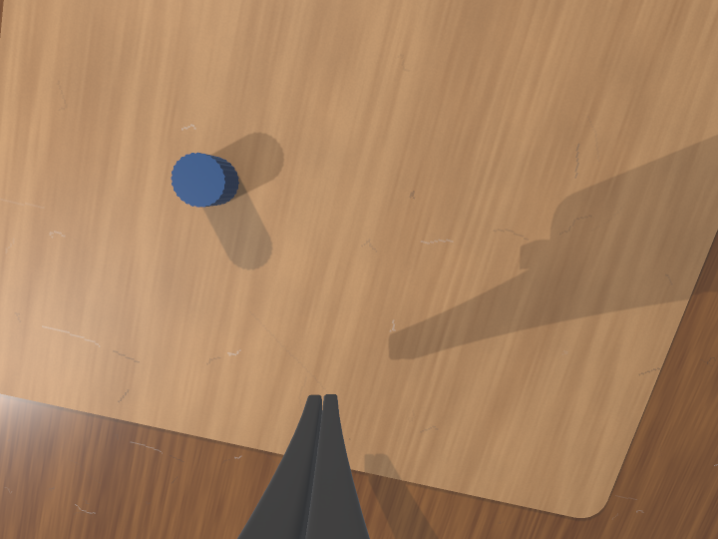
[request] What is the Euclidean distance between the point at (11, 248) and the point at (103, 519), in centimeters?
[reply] 13.1
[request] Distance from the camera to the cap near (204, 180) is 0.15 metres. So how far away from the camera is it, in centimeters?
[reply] 15
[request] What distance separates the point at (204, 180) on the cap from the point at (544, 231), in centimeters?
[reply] 13.3
